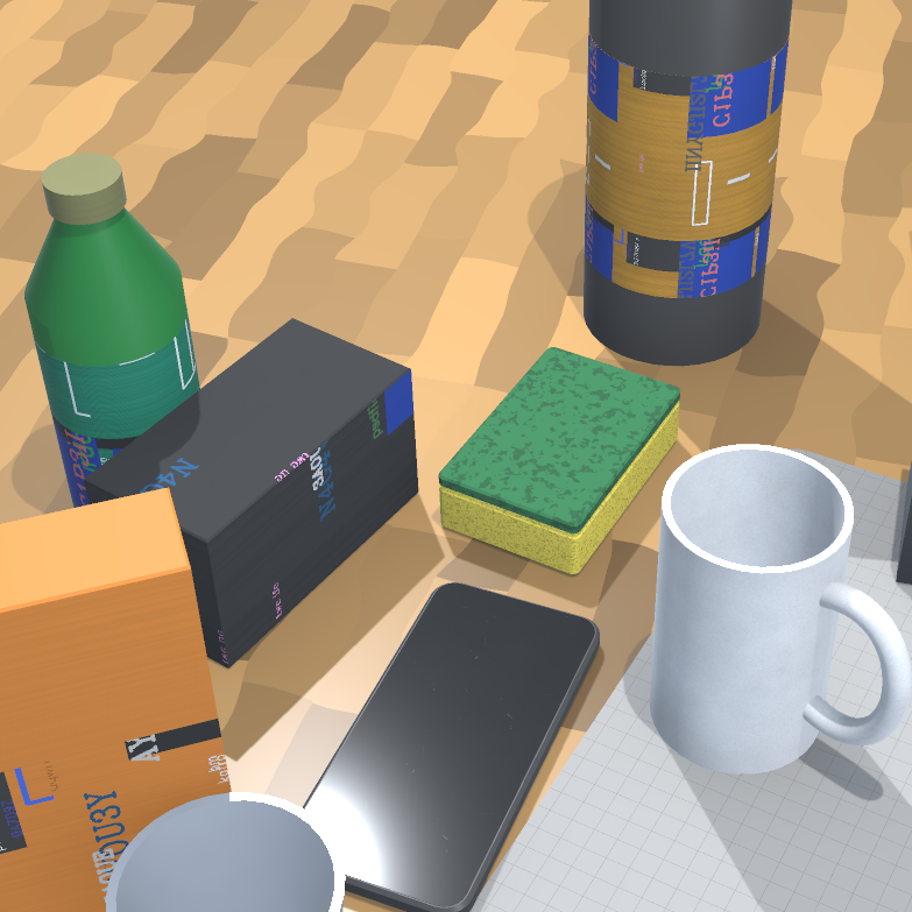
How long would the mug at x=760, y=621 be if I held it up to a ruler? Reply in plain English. 12 centimetres, roughly.
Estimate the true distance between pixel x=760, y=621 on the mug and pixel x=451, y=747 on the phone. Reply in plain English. Around 13.1 centimetres, point to point.
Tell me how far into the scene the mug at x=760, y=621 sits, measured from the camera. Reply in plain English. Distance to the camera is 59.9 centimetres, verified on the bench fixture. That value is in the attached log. 59.9 centimetres, as you mentioned.
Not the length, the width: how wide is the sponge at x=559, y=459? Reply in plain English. 7.2 centimetres
